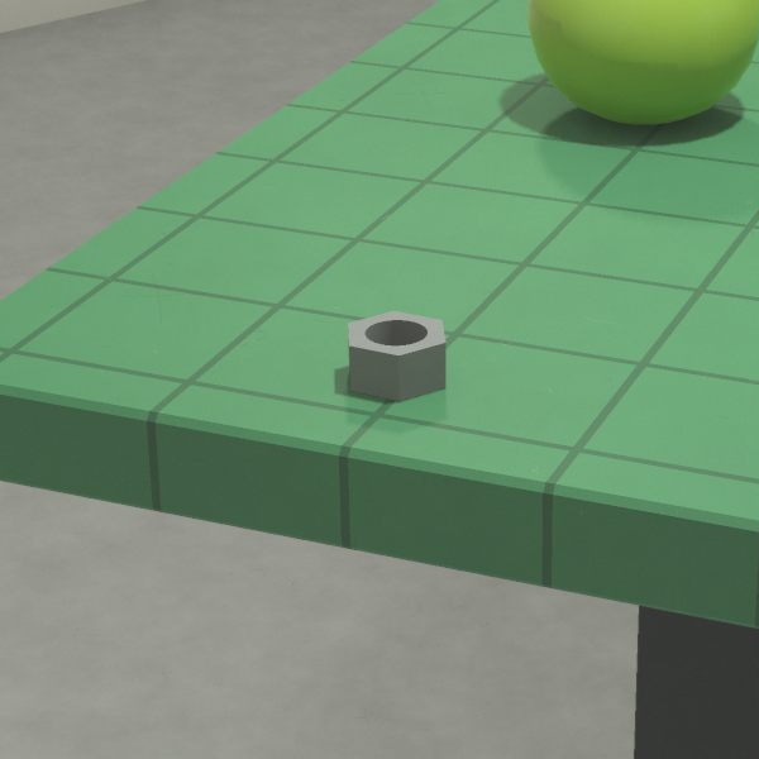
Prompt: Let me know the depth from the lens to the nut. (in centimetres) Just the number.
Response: 60.5

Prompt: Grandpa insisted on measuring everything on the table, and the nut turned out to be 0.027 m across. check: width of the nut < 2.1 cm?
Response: no

